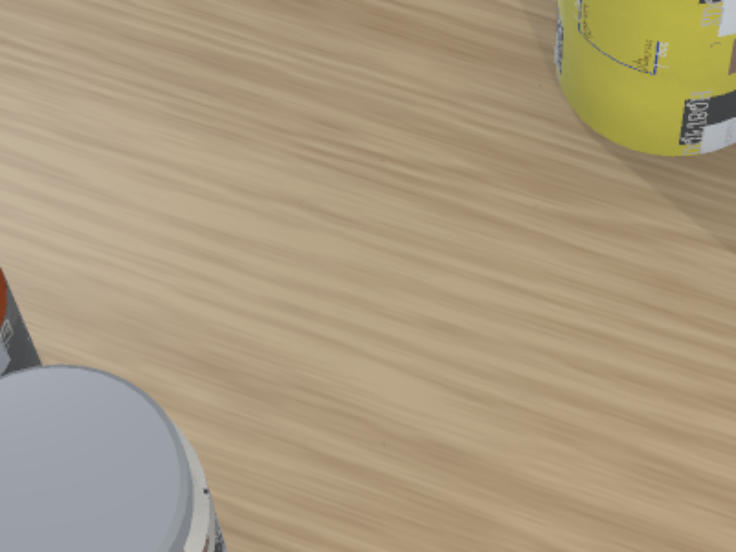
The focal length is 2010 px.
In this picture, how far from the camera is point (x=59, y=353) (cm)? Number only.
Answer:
70.7
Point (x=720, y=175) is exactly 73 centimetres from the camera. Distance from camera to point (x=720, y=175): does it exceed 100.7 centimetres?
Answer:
no
